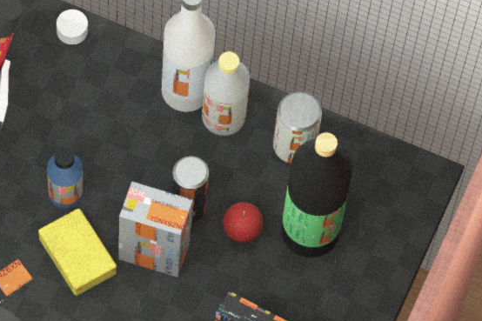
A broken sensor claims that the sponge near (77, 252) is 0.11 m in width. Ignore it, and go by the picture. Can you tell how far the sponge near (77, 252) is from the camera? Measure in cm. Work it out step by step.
True size ≈ 7.6 cm
Edges: (56, 266), (98, 239)
Size in the image = √((98 − 56)² + (266 − 239)²) = 50 px
Focal length ≈ 2570 px
Depth = focal length × true size / size in the image = 2570 × 7.6 / 50 = 390.6 cm
